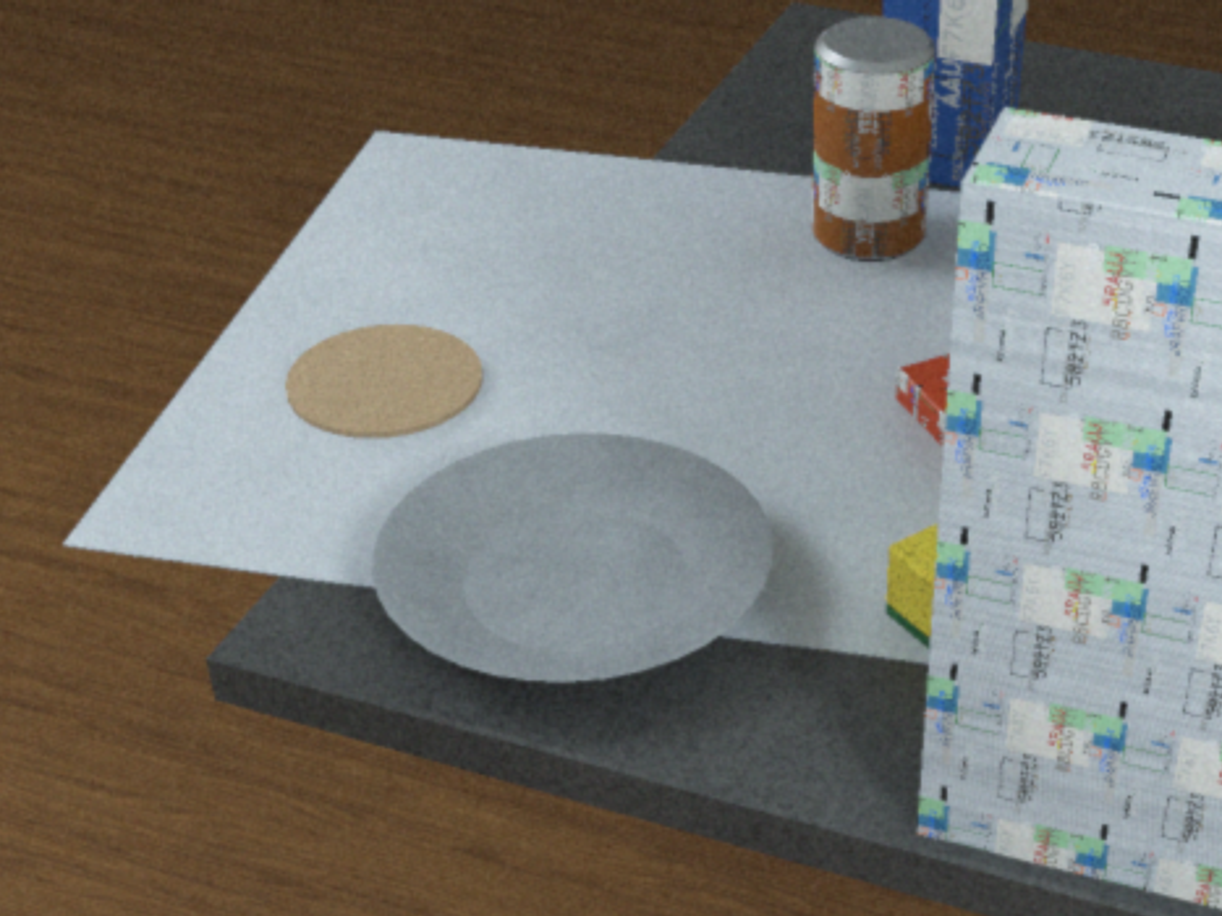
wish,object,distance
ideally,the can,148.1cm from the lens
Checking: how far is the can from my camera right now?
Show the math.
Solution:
Actual size ≈ 13.3 cm
Endpoints: (871, 260), (875, 17)
Apparent size = √((875 - 871)² + (260 - 17)²) = 243 px
Focal length ≈ 2070 px
Depth = focal length · actual size / apparent size = 2070 · 13.3 / 243 = 113.3 cm
